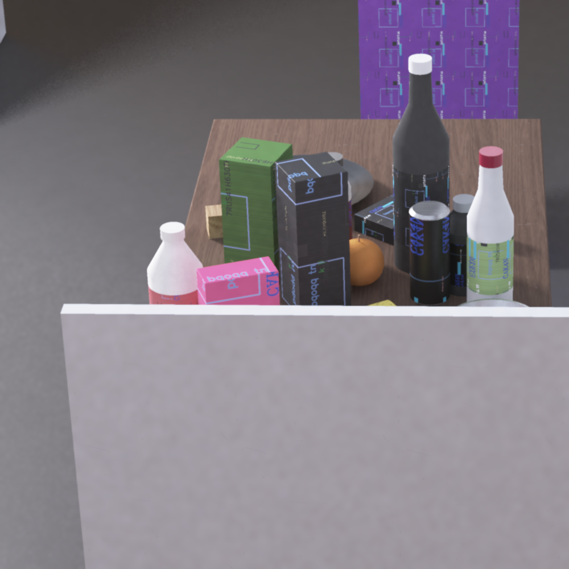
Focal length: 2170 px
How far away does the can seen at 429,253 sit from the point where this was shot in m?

2.83 metres.

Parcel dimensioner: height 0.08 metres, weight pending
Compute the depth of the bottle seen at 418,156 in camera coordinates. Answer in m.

2.87 metres.

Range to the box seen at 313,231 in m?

2.8 metres.

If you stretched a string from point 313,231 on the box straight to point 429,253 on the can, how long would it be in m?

0.16 metres.

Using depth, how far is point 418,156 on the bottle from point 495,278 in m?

0.2 metres.

